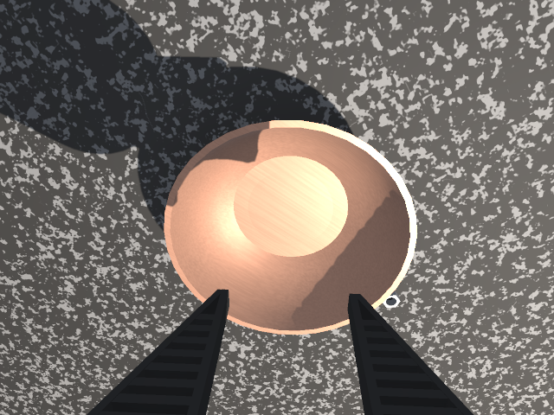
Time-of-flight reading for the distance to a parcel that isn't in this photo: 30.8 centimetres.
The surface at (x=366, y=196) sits 20.2 centimetres from the camera.
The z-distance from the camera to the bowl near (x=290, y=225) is 22.2 centimetres.
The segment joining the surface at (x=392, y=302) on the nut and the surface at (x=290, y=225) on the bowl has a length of 8.4 centimetres.
